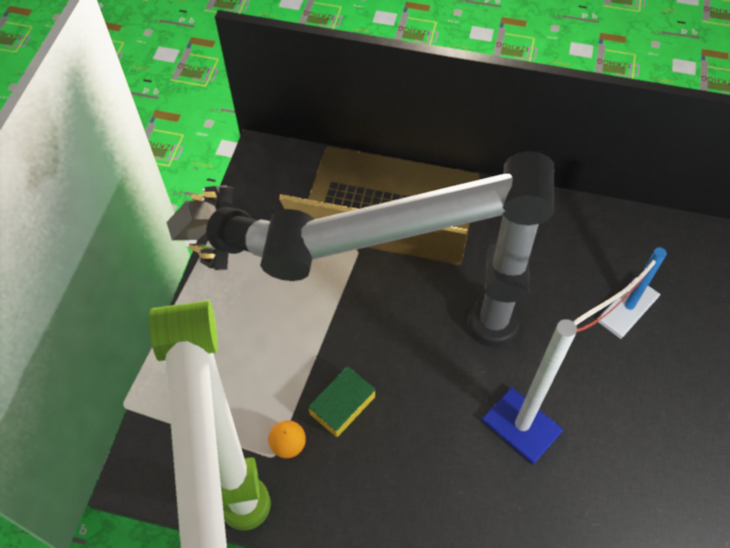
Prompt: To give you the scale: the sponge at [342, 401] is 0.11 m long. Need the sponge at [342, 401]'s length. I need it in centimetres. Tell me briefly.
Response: 11 cm end to end.

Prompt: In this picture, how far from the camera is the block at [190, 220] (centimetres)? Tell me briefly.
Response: 134 cm from the camera.

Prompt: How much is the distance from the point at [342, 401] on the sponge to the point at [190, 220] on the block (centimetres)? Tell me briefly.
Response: It comes to 42 cm.

